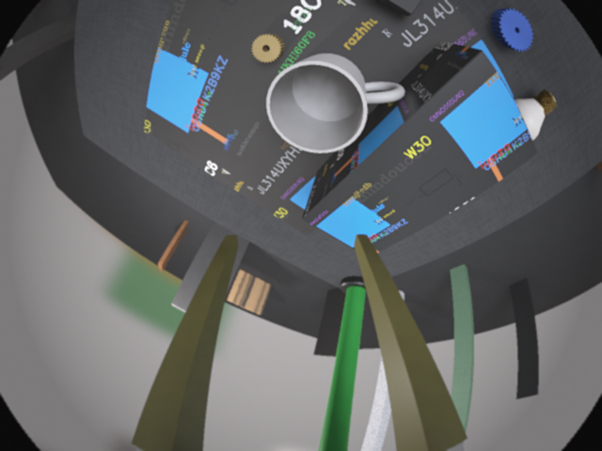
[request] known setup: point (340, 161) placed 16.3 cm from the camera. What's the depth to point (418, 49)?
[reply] 10.3 cm.
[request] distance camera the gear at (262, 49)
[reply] 12.6 cm.
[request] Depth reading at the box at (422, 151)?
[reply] 10.5 cm.
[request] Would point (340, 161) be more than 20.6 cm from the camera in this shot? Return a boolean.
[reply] False
